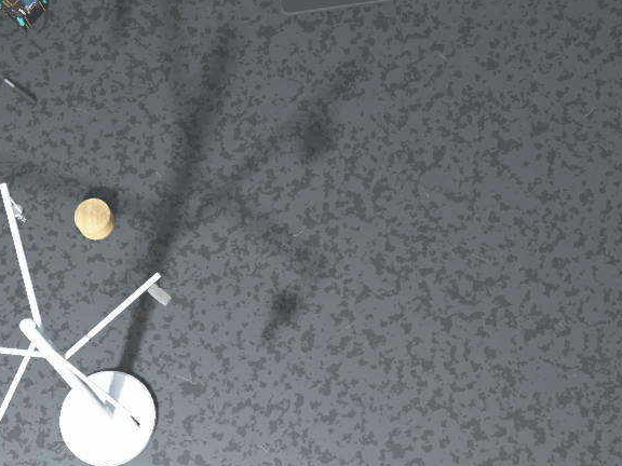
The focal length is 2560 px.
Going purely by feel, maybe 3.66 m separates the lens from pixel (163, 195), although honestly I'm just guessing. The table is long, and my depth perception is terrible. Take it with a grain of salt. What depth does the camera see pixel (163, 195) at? Somewhere near 3.3 m.
